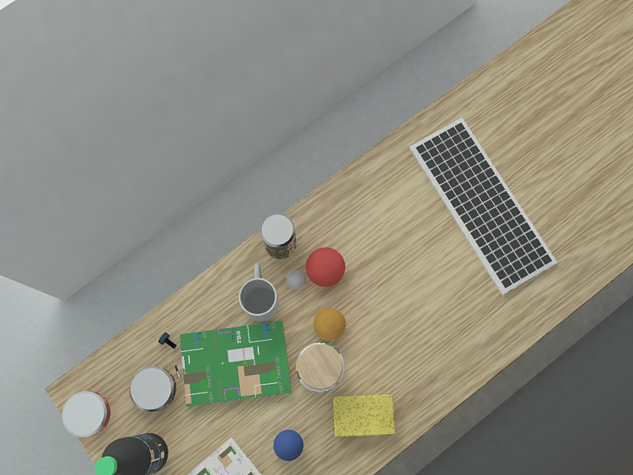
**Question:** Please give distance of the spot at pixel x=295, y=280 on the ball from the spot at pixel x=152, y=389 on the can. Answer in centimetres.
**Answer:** About 34 centimetres, straight-line.

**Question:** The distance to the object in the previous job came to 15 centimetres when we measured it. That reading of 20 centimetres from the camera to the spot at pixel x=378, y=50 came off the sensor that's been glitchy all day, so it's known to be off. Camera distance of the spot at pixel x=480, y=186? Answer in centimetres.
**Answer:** The depth is 148 centimetres.

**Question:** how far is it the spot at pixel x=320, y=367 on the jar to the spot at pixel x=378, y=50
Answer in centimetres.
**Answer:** They're about 116 centimetres apart.

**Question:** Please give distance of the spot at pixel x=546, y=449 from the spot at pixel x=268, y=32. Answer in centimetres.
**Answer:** Somewhere around 103 centimetres.

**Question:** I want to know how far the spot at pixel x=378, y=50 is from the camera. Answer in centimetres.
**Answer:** 214 centimetres from the camera.

